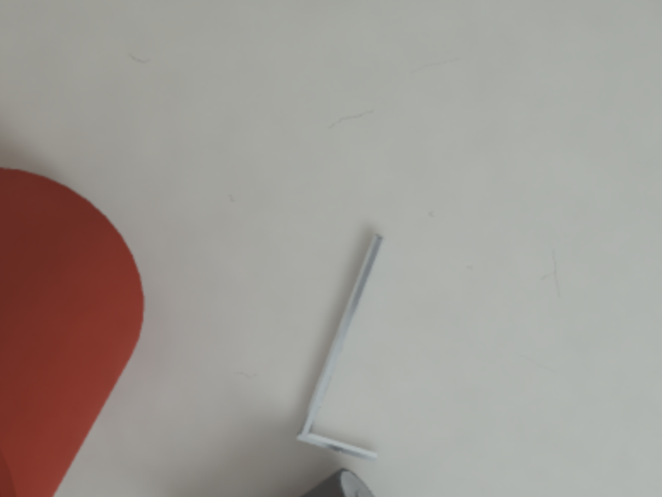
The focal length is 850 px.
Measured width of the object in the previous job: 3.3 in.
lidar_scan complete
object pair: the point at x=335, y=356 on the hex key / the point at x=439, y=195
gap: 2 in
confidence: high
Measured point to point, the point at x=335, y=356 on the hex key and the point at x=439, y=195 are 2 in apart.
